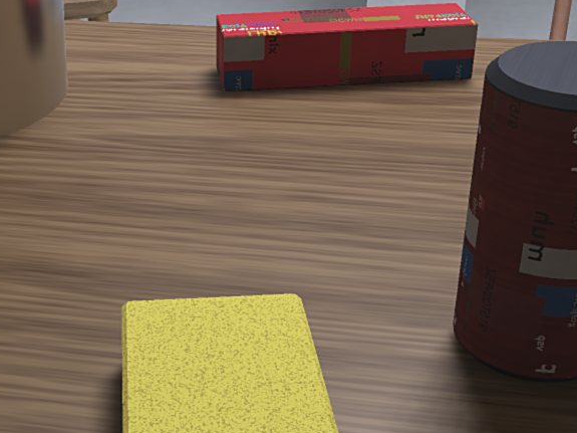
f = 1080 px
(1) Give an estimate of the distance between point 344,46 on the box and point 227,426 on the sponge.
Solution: 40.2 centimetres
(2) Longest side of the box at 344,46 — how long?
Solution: 17.1 centimetres
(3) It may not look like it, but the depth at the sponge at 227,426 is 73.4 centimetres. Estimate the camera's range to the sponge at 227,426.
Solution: 73.4 centimetres
